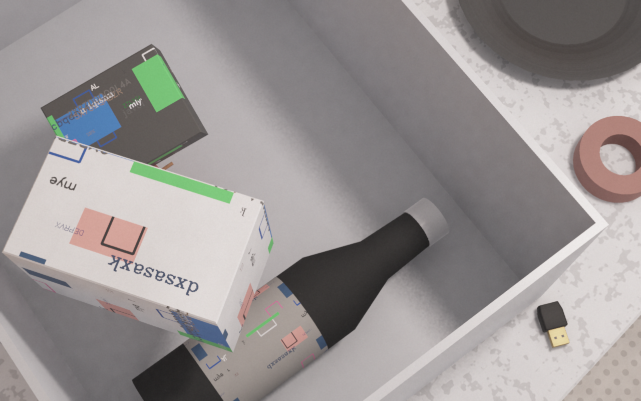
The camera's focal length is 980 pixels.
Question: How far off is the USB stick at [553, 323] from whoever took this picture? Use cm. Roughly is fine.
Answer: 68 cm.

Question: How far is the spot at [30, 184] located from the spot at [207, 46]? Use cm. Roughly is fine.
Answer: 17 cm.

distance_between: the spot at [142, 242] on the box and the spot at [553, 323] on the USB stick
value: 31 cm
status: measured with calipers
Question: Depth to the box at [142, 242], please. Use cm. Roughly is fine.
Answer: 51 cm.

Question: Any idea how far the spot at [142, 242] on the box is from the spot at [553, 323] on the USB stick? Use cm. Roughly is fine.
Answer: 31 cm.

